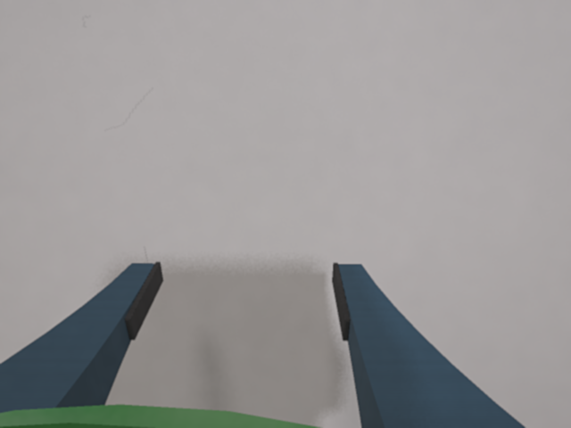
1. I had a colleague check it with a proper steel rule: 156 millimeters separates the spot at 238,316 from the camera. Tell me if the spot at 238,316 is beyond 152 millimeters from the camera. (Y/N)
Y
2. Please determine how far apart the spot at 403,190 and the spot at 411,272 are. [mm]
35
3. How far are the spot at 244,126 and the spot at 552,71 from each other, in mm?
98
